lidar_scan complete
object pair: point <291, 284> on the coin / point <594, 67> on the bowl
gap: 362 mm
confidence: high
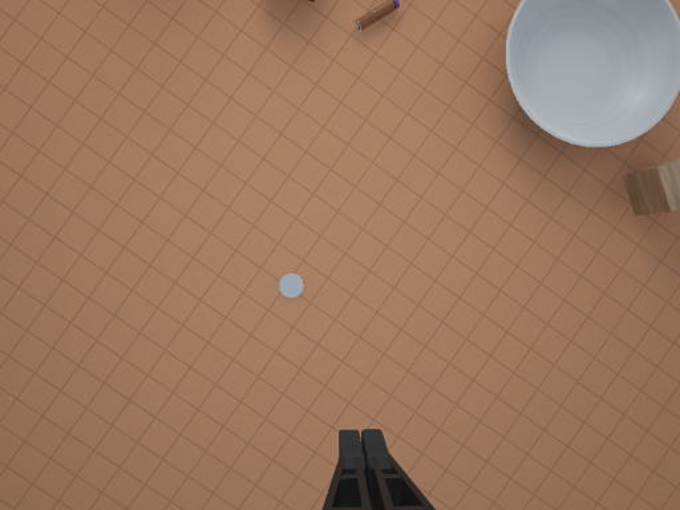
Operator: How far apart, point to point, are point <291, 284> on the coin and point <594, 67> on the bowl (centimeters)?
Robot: 36.2
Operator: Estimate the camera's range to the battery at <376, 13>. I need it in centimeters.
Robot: 37.2
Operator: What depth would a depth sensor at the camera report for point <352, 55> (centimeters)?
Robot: 38.2
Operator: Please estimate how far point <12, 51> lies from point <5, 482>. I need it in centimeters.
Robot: 40.6
